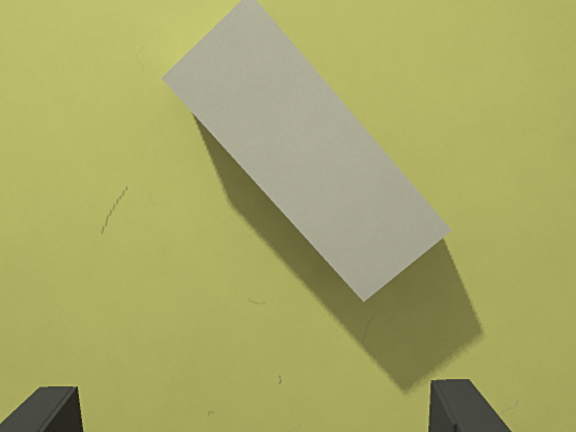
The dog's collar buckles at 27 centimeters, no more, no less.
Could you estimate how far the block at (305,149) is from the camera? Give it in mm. Approximately 121 mm
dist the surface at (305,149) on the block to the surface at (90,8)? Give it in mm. Approximately 71 mm
